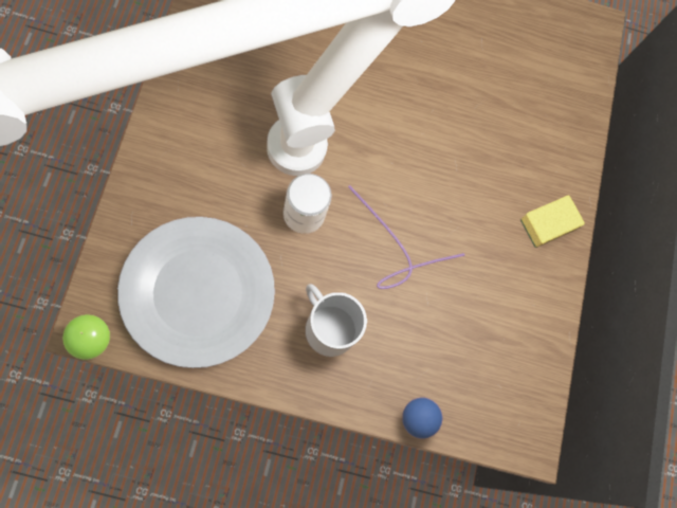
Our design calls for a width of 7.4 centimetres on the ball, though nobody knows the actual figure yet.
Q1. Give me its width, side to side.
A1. 6.3 centimetres

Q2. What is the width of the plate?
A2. 25.6 centimetres

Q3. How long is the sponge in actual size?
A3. 10.2 centimetres

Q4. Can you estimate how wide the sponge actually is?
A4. 6.4 centimetres

